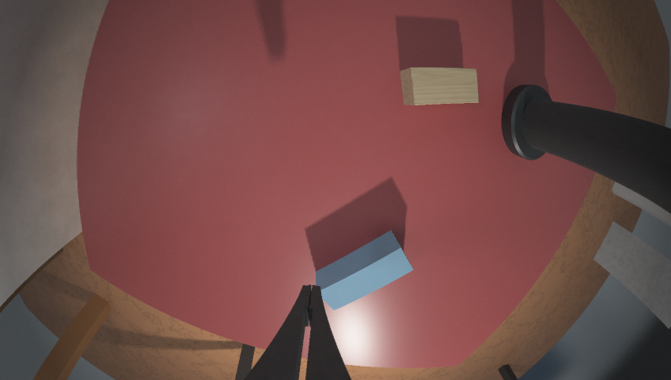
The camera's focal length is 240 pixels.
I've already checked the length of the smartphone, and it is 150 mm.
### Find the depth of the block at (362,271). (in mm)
The distance from the camera to the block at (362,271) is 233 mm.

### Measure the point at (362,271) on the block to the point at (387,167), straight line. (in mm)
Measured in 3D, the distance from the point at (362,271) on the block to the point at (387,167) is 106 mm.

